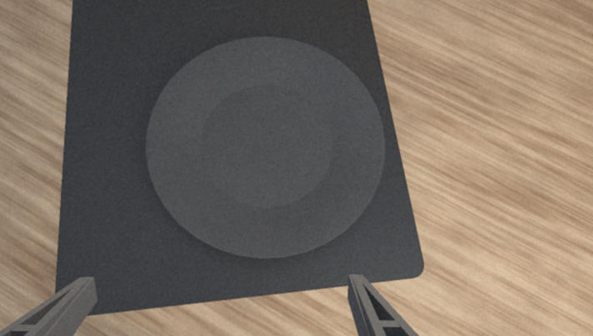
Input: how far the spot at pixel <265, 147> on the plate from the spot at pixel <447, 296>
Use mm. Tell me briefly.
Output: Just about 230 mm.
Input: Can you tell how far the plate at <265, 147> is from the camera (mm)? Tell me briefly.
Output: That's 409 mm.
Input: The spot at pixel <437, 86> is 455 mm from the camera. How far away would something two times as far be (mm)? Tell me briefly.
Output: Going by the figure you gave, it's 910 mm.
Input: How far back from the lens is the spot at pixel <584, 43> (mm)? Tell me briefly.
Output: 490 mm.
